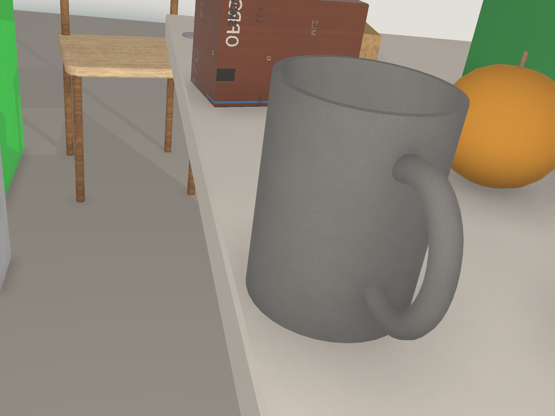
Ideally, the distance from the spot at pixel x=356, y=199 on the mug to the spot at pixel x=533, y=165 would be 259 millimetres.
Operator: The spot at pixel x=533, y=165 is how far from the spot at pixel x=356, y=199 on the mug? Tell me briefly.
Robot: I'd say 188 millimetres.
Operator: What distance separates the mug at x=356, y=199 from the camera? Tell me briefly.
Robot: Its depth is about 195 millimetres.
